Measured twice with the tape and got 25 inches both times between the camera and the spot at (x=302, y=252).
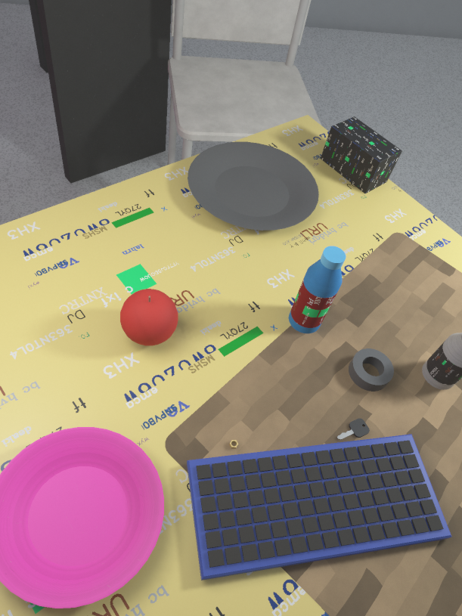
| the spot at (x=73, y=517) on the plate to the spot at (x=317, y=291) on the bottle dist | 12 inches |
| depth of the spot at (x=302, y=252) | 25 inches |
